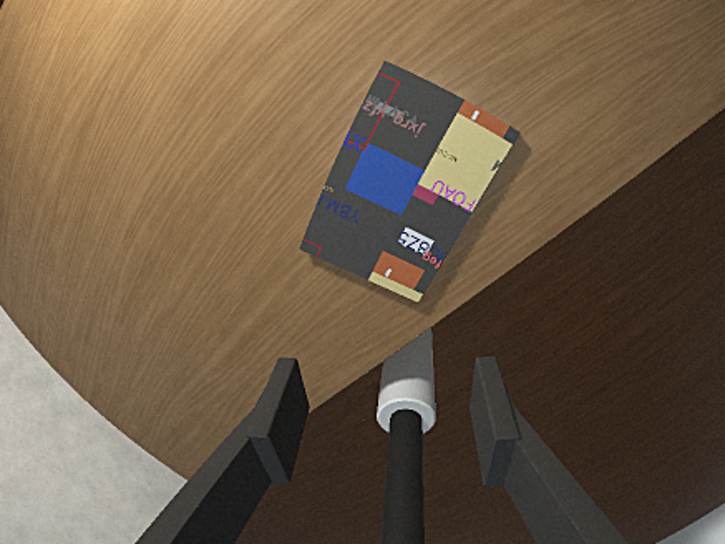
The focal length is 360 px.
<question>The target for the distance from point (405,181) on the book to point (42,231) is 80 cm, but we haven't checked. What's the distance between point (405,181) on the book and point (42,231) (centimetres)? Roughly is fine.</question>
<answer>65 cm</answer>
